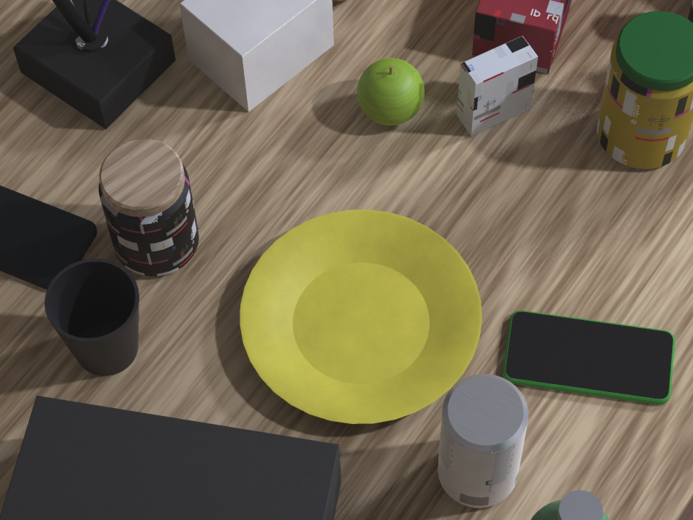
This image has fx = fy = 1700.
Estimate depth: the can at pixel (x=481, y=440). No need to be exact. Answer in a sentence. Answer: It's 1.3 meters away.
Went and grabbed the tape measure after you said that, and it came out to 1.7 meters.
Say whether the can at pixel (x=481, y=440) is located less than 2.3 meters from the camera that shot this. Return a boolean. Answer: True
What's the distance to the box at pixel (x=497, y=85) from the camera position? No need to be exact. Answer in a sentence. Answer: The depth is 2 meters.
